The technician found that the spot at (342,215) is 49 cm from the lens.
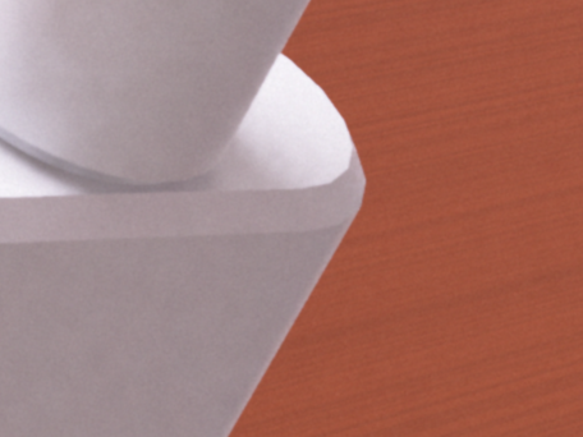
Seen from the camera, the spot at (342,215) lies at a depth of 49 cm.
